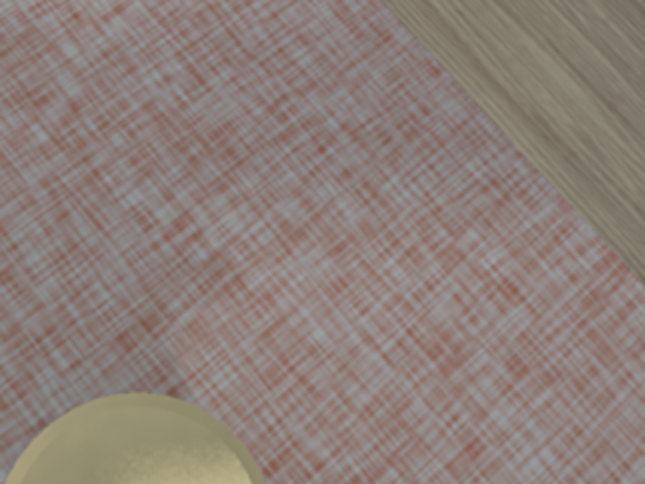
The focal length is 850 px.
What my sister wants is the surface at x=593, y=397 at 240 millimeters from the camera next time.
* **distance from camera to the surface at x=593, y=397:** 376 millimeters
